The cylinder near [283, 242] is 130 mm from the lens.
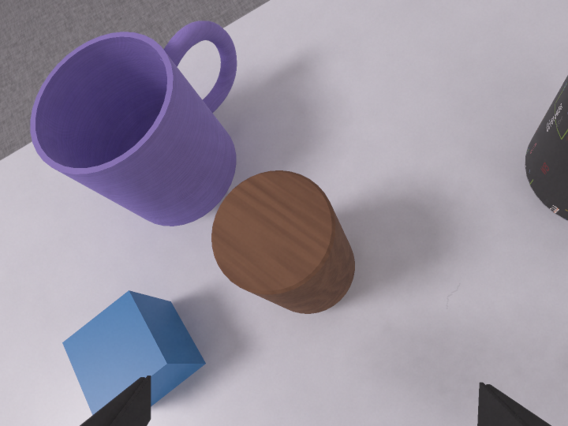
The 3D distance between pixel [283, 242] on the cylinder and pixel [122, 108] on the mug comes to 122 mm.
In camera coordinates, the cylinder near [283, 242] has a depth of 130 mm.
